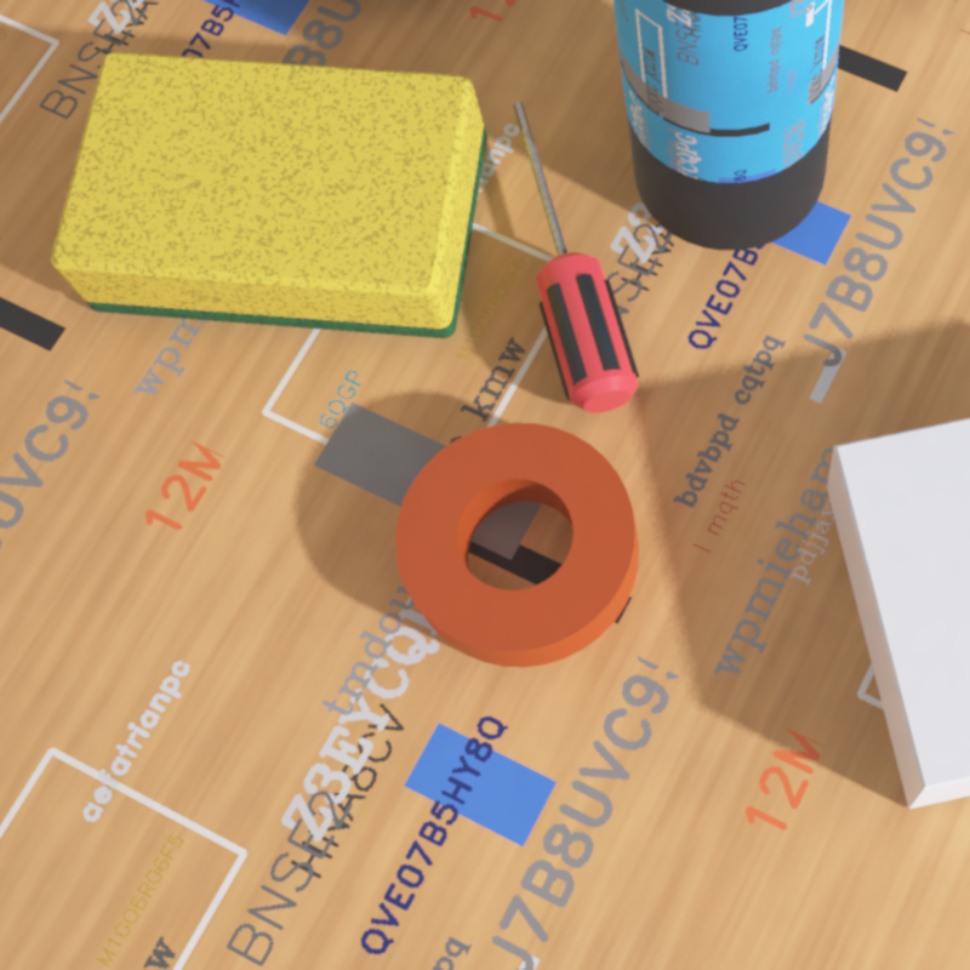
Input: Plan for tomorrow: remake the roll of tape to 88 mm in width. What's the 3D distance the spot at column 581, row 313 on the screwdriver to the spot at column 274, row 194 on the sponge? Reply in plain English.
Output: roughly 96 mm
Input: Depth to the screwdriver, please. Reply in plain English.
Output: Depth: 440 mm.
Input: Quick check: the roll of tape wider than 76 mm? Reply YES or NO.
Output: NO
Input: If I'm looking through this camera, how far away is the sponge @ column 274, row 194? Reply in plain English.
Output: Looks like 444 mm.
